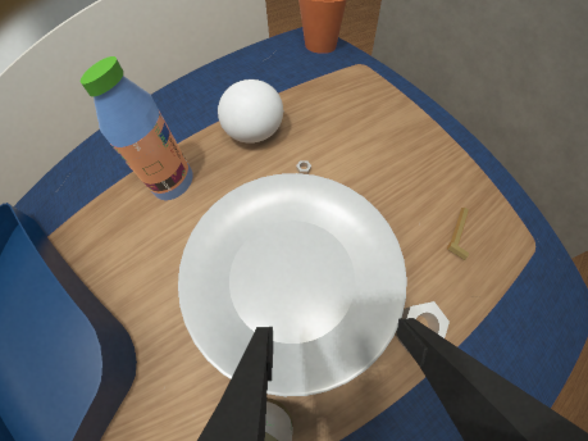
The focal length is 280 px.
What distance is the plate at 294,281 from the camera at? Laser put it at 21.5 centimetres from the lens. 21.5 centimetres
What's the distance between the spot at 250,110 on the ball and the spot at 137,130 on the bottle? around 9.8 centimetres
